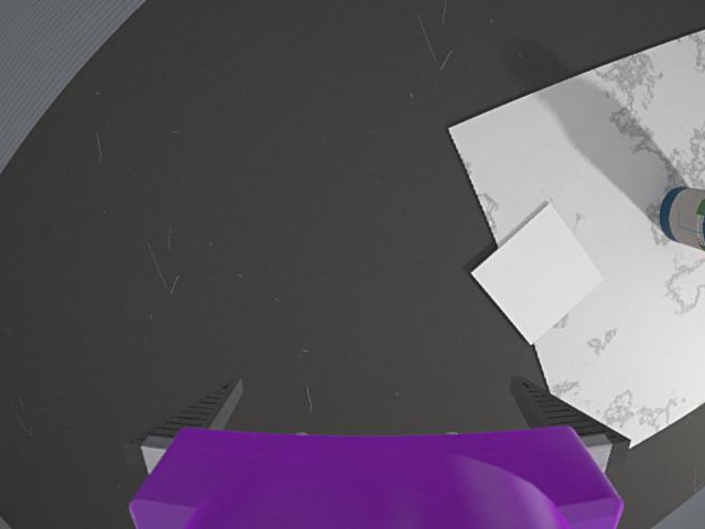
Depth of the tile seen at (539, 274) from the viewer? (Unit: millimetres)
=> approx. 340 mm
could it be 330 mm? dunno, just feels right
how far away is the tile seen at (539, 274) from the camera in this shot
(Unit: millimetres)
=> approx. 340 mm
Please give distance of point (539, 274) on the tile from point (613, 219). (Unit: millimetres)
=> approx. 79 mm
